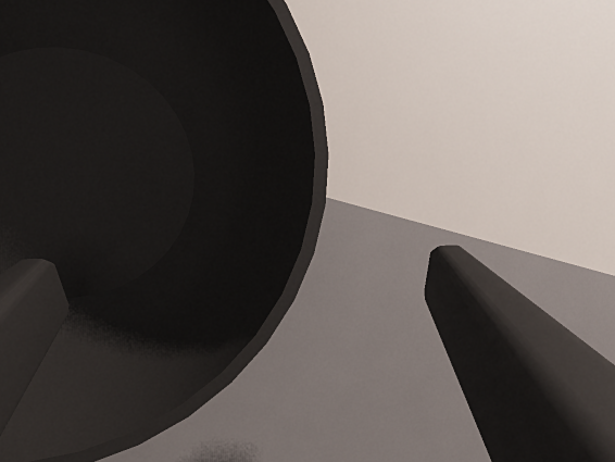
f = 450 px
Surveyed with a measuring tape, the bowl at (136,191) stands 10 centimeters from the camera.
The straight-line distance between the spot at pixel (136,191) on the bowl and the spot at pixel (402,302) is 7.1 centimeters.
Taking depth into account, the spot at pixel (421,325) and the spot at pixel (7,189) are 10.2 centimeters apart.
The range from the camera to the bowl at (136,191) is 10 centimeters.
